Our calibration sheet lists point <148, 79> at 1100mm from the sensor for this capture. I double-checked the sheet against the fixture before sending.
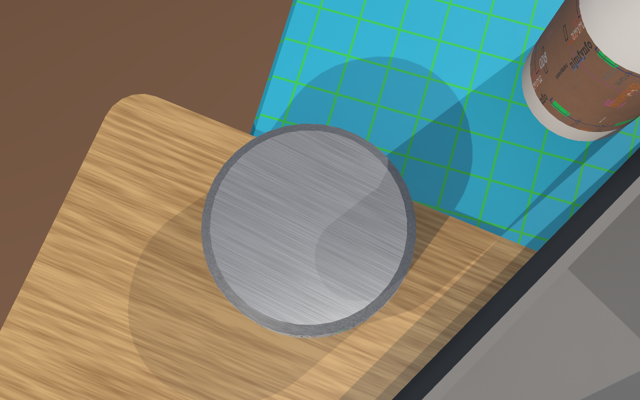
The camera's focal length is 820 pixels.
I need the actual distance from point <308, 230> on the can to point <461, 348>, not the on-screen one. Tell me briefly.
Straight line: 67mm.
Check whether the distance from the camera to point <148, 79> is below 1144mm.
Yep
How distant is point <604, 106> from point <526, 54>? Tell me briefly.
59mm
